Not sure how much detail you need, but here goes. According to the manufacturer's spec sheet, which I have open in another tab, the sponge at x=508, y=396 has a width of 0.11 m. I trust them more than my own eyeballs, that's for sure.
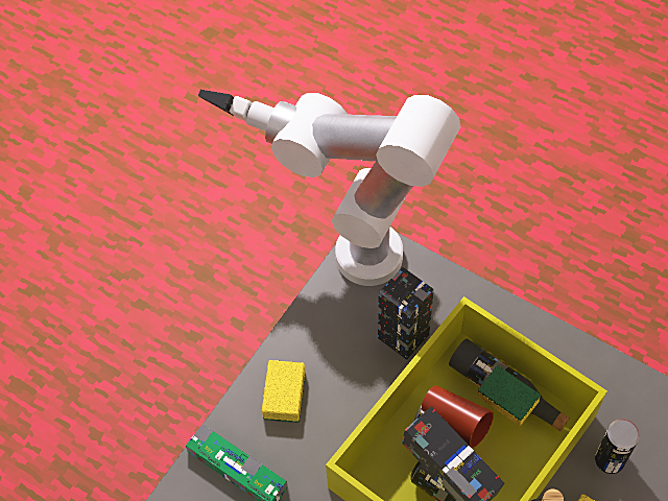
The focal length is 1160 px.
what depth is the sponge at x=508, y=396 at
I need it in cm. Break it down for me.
Real size ≈ 11.0 cm, as given
Edges: (487, 380), (530, 410)
Apparent size = √((530 - 487)² + (410 - 380)²) = 52 px
Distance from the camera = focal length · real size / apparent size = 1160 · 11.0 / 52 = 245.4 cm
